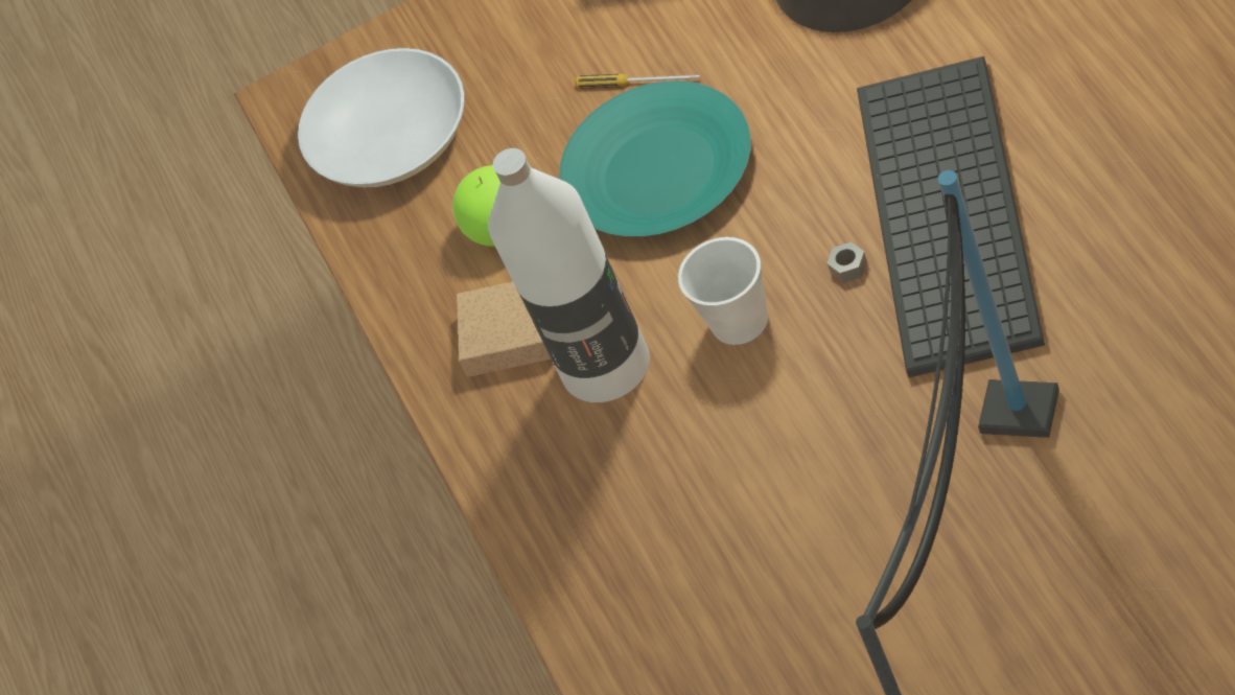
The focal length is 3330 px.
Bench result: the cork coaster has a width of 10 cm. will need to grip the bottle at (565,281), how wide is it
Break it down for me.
Distance from the camera ≈ 303.7 cm
Edges: (519, 294), (605, 252)
Size in the image = √((605 - 519)² + (294 - 252)²) = 96 px
True size = distance from the camera × size in the image / focal length = 303.7 × 96 / 3330 = 8.8 cm
